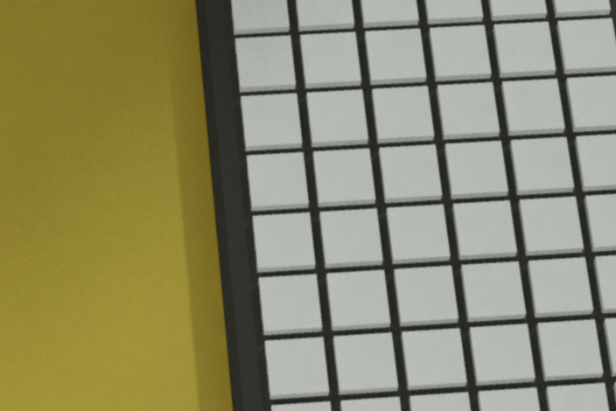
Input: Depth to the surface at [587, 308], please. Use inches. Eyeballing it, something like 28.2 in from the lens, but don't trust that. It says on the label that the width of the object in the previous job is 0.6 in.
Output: Around 30.5 in.
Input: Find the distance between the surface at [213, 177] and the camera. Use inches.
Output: Around 31.3 in.
